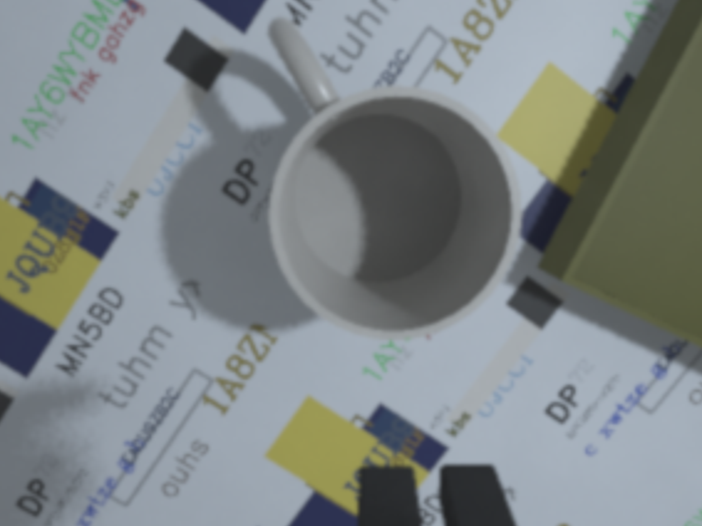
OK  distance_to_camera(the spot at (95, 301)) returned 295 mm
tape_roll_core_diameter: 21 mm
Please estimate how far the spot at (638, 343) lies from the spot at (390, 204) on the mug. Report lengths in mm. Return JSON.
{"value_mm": 138}

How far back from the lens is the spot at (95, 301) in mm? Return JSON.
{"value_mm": 295}

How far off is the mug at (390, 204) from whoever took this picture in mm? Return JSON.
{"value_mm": 287}

